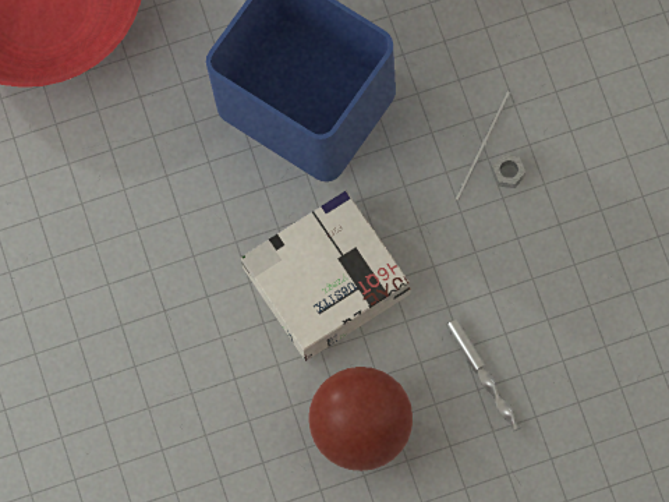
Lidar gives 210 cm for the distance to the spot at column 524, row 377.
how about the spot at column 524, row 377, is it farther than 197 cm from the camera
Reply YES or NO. YES
